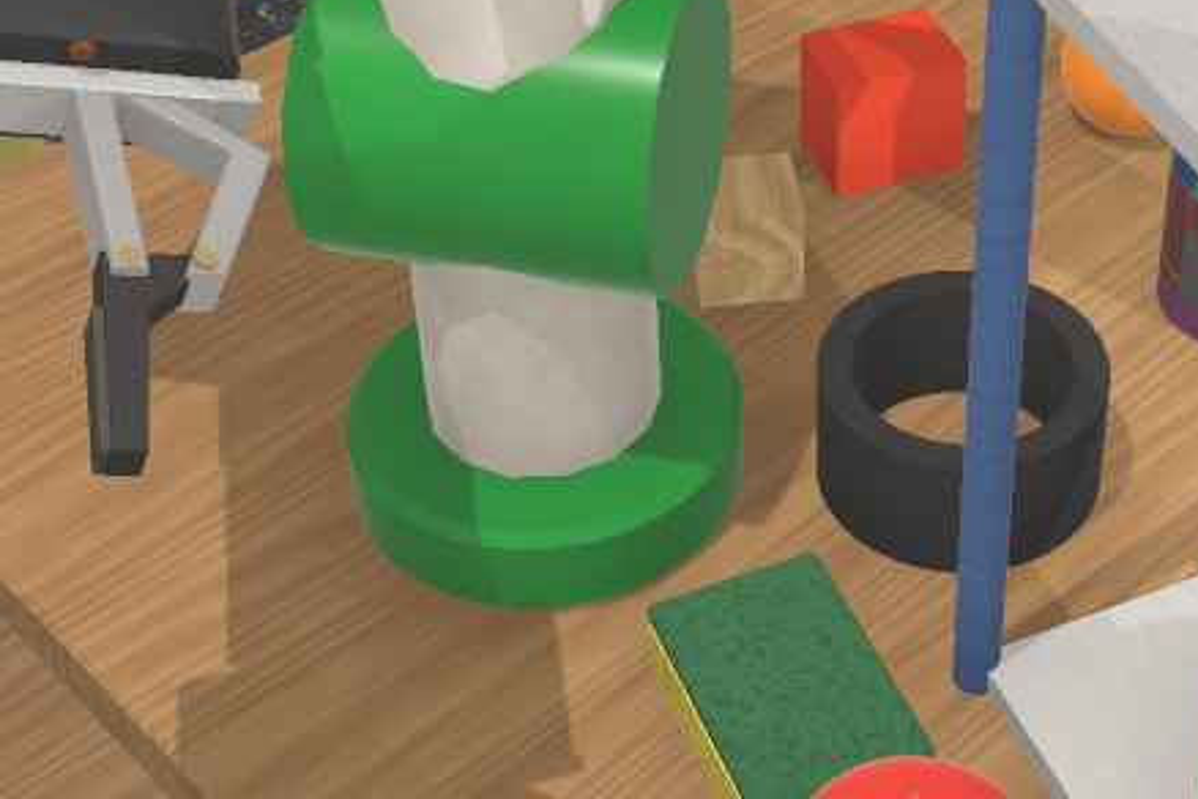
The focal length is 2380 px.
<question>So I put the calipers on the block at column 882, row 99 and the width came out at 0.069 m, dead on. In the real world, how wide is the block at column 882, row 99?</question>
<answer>0.069 m wide.</answer>
